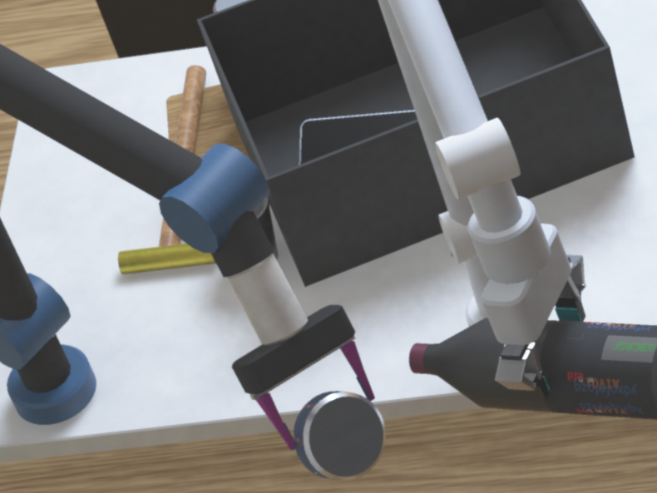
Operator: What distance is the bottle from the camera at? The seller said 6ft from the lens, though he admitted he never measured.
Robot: That's 8.4ft.
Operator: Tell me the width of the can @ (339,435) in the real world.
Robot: I'd estimate 0.3ft.
